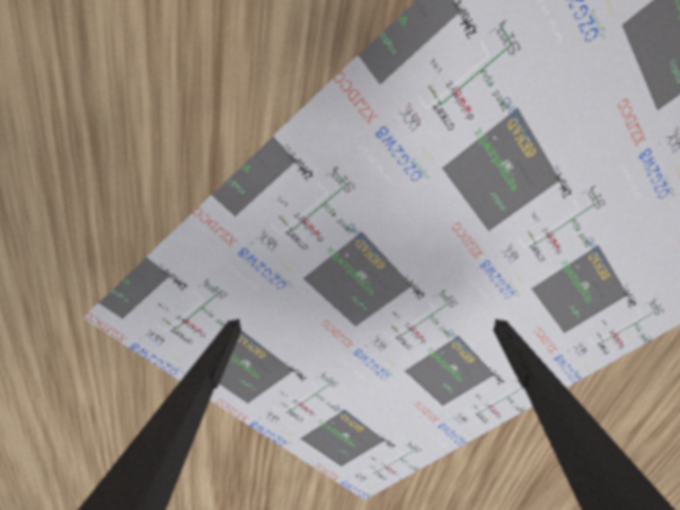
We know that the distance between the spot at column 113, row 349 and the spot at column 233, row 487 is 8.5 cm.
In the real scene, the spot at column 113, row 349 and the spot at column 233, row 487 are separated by 8.5 cm, point to point.
